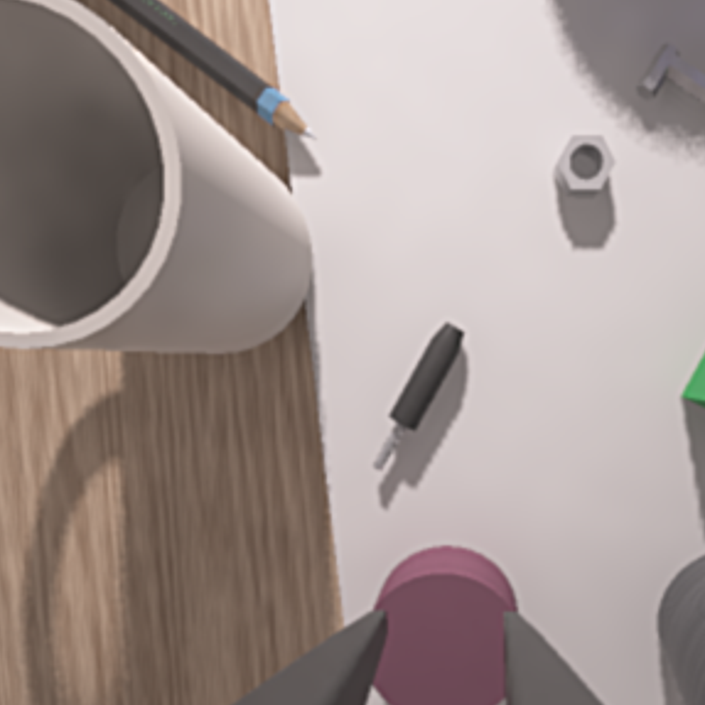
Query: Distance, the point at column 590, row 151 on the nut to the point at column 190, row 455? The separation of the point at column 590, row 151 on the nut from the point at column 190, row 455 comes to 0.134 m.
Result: 0.134 m.
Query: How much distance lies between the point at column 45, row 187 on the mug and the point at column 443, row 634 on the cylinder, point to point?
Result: 0.132 m.
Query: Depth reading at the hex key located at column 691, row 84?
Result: 0.118 m.
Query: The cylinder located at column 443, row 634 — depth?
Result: 0.116 m.
